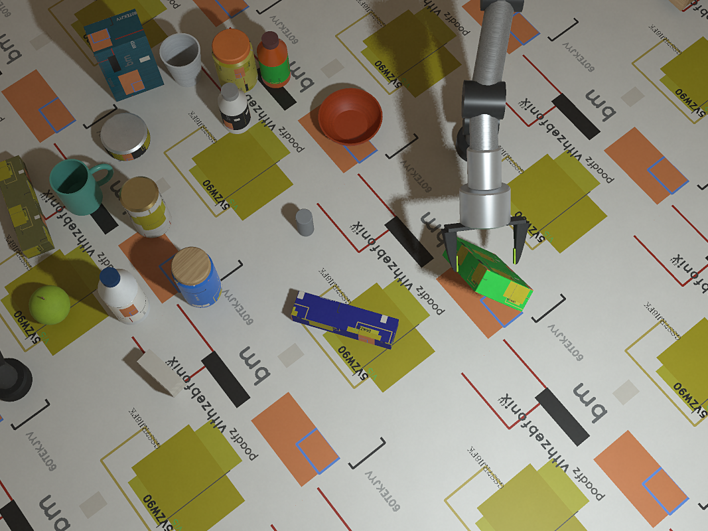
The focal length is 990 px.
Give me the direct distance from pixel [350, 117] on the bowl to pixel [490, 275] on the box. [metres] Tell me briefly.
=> Looks like 0.52 m.
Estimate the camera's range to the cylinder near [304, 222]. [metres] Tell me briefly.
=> 1.69 m or so.
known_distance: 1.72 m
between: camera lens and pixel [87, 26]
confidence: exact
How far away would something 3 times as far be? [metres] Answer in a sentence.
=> That would be 5.16 m.
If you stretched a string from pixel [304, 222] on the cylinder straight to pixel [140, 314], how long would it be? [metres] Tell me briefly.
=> 0.32 m
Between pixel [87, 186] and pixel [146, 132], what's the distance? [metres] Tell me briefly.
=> 0.16 m
